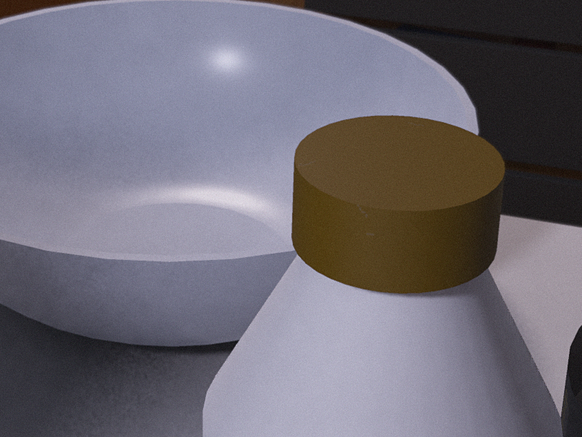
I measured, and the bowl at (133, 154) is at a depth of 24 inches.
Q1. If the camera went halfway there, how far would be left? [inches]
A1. 12 inches.

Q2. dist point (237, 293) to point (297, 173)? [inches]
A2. 8 inches.

